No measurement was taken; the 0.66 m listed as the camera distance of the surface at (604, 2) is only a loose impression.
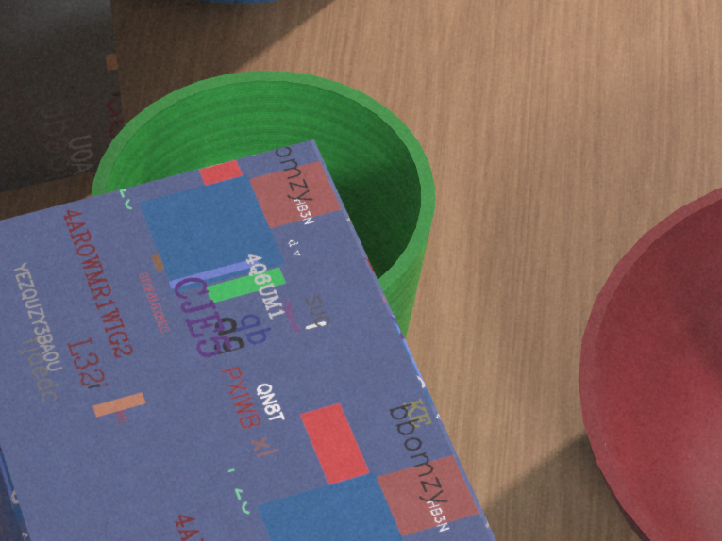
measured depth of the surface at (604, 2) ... 0.714 m
